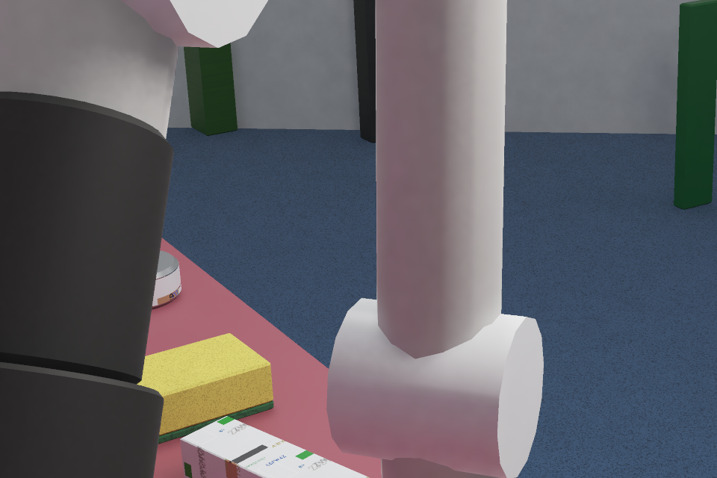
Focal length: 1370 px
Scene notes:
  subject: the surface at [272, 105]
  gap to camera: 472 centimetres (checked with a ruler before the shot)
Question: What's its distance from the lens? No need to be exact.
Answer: It's 472 centimetres.

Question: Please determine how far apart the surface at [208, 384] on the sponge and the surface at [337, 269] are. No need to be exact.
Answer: 226 centimetres

